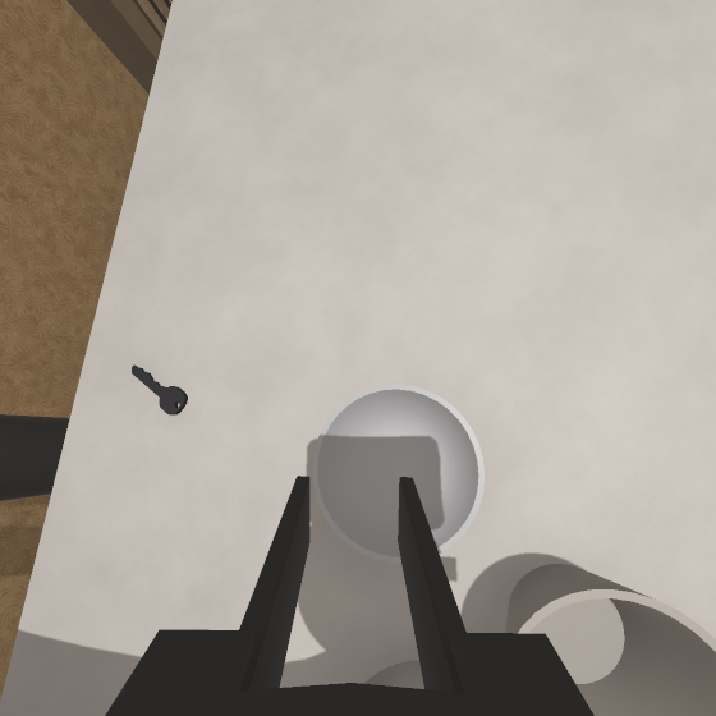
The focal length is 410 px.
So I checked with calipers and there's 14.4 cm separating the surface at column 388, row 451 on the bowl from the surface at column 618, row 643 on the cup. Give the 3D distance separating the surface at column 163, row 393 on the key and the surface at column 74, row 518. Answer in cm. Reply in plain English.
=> Straight line: 10.6 cm.
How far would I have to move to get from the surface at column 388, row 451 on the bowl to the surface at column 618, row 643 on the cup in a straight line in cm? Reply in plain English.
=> Straight line: 14.4 cm.
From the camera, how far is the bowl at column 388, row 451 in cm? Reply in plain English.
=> 24.1 cm.
